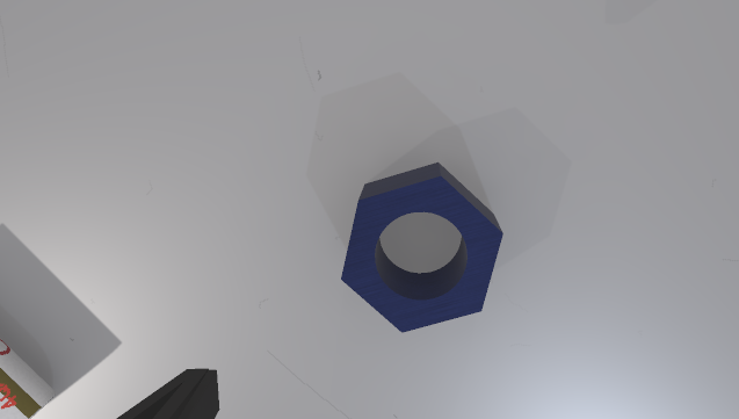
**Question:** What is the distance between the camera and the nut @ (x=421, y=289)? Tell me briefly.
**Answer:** I'd say 170 mm.

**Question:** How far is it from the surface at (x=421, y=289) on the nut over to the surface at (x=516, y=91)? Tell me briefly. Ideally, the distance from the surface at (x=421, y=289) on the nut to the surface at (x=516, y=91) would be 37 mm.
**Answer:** I'd say 61 mm.

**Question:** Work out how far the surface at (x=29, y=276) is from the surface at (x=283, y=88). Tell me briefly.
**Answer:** That's roughly 99 mm.

